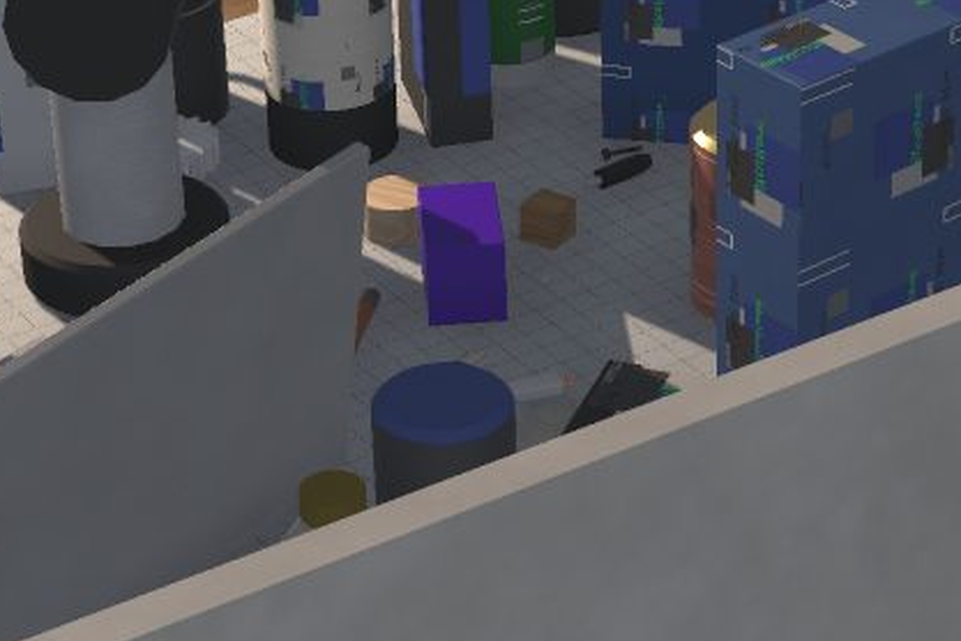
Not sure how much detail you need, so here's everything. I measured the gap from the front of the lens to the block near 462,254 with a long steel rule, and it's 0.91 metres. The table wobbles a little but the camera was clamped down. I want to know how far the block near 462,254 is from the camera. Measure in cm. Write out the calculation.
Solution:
Depth = 91.0 cm, as given
Answer: 91.0 cm
